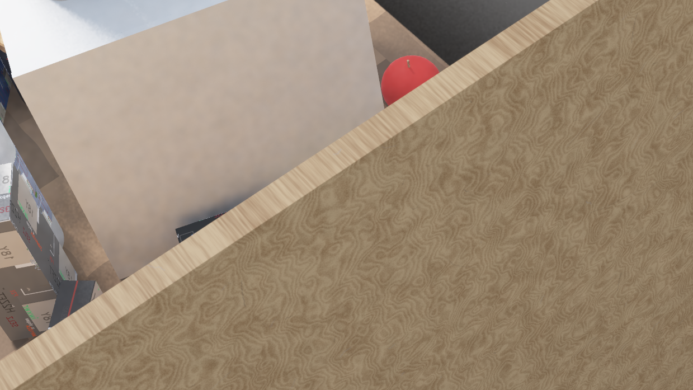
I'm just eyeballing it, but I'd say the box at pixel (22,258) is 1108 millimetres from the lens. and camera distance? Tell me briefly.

Close to 1186 millimetres.

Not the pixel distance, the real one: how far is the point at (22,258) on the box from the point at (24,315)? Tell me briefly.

Looks like 99 millimetres.

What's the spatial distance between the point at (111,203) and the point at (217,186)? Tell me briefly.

Roughly 108 millimetres.

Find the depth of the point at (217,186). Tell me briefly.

1267 millimetres, roughly.

